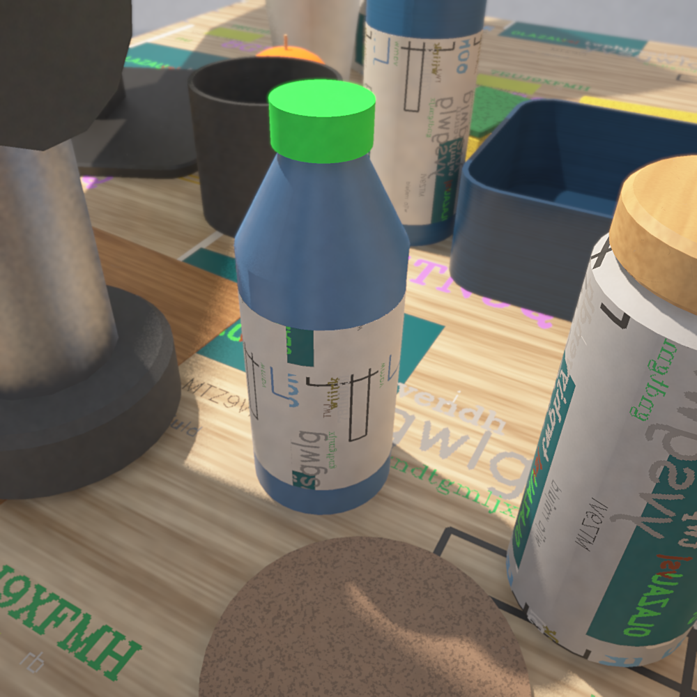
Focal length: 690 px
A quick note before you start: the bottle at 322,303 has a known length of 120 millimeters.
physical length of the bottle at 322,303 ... 120 millimeters
